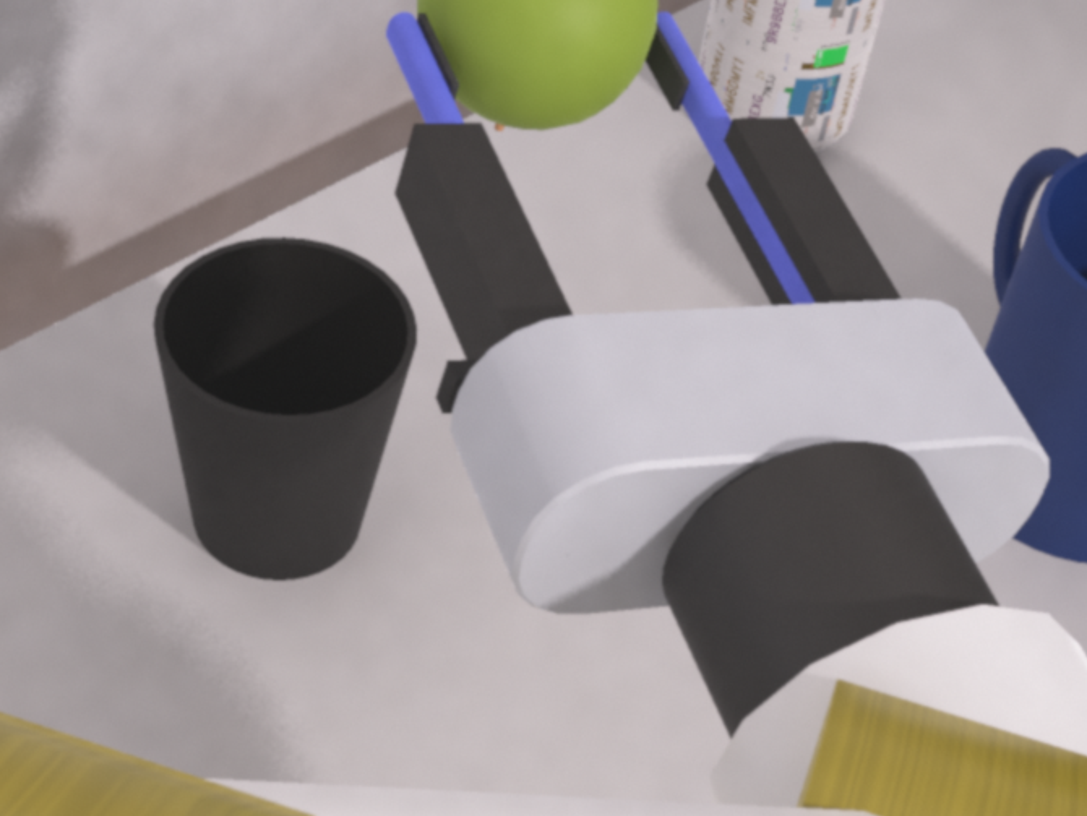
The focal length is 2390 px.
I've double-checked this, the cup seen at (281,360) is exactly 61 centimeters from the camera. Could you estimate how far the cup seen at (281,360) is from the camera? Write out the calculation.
Distance from the camera ≈ 61.0 cm (as stated)
So the depth is 61.0 cm.
